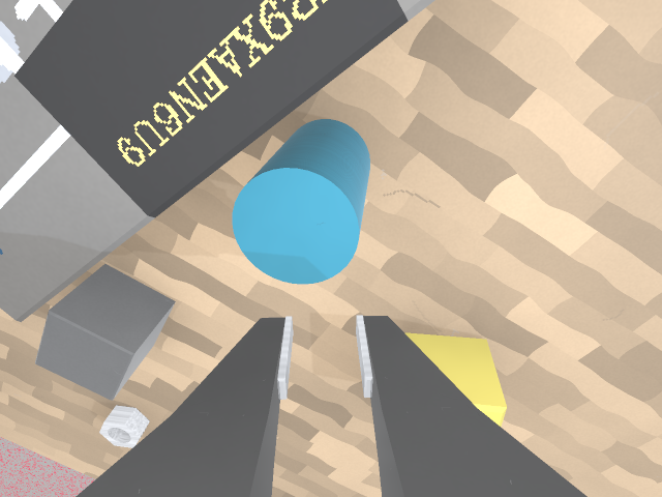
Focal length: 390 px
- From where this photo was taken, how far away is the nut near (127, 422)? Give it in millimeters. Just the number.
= 164
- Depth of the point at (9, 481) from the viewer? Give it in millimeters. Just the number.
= 222
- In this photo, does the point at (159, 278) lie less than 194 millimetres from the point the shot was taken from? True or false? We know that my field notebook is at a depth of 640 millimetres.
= True.
